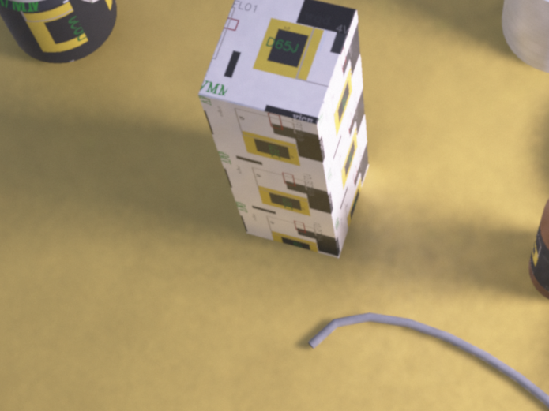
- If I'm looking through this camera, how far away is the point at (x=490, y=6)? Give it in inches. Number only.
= 37.2
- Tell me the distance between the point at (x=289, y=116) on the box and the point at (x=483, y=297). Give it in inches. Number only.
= 10.1
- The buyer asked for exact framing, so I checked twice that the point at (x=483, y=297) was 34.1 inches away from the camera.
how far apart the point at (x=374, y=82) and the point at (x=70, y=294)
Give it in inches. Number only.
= 11.1
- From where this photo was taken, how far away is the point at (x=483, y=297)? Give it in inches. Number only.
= 34.1
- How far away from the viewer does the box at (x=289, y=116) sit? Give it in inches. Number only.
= 26.9
